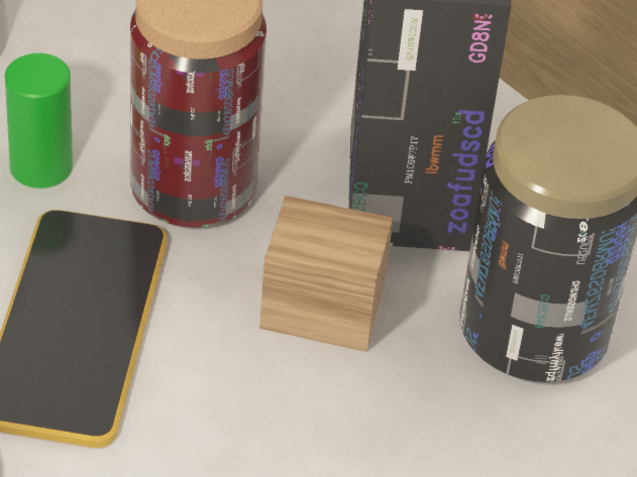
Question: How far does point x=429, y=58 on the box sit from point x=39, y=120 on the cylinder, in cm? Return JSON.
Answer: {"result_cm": 21.7}

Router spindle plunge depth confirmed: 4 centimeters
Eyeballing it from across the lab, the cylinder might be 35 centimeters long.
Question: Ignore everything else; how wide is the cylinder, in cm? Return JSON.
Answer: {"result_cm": 3.4}

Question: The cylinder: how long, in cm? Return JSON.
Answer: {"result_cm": 7.7}

